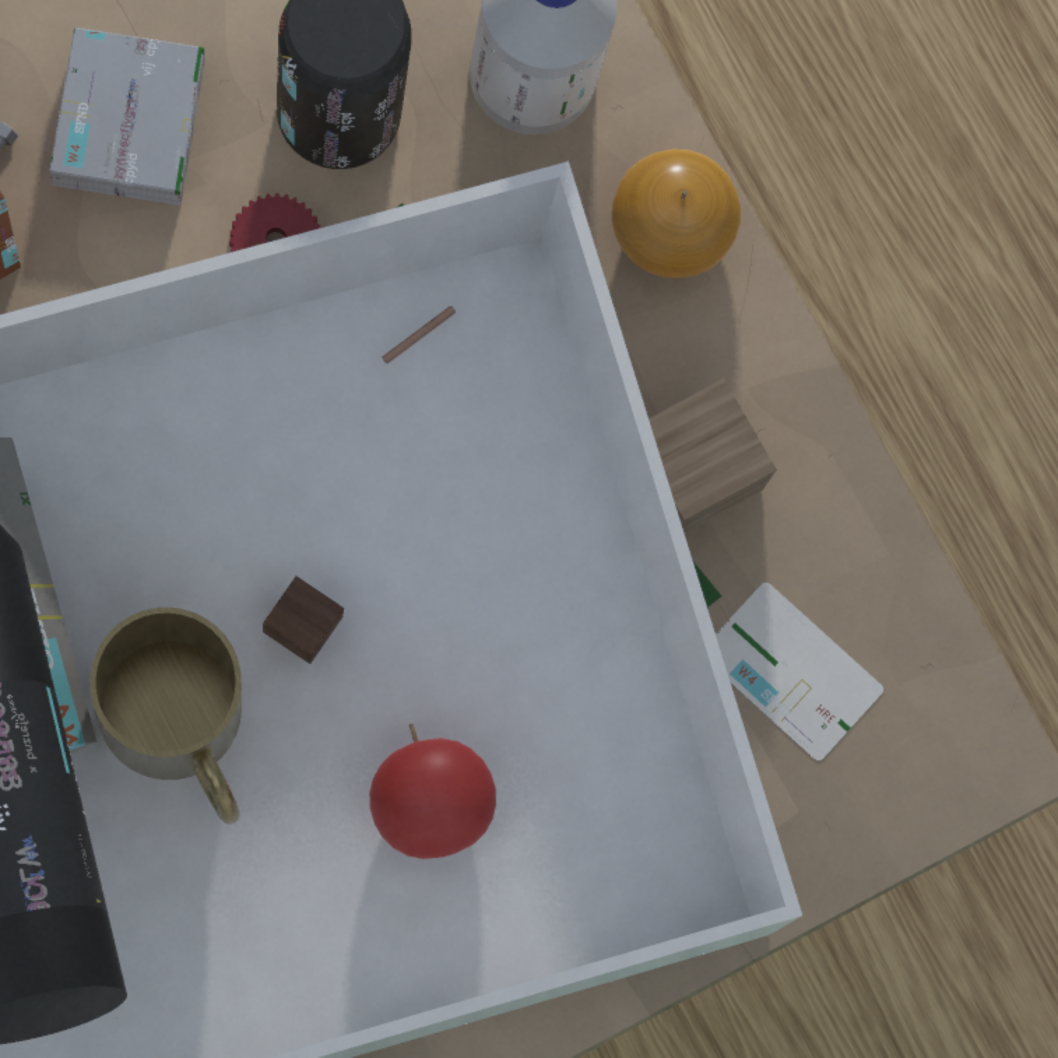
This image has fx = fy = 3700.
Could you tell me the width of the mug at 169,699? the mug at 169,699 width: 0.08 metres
Using the given value, 0.08 metres.
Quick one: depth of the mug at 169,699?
That's 2.06 metres.
